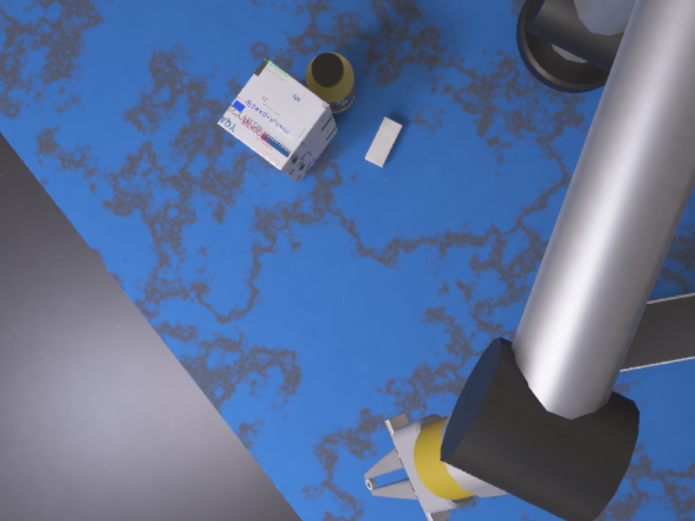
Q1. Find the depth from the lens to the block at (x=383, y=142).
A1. 96 cm.

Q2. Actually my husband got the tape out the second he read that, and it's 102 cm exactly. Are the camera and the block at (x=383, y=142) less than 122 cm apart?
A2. Yes.

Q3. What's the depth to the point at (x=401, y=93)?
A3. 103 cm.

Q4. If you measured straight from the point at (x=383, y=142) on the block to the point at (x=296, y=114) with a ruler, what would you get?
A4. 20 cm.

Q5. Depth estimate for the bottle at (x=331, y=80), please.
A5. 90 cm.

